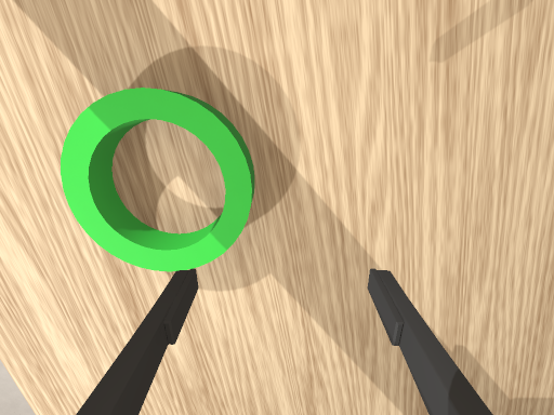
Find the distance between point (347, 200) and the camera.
Roughly 7.4 inches.
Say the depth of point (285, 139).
6.9 inches, roughly.
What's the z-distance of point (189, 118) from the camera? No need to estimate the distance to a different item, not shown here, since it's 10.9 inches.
Approximately 5.8 inches.
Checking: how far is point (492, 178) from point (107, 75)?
Just about 9.6 inches.
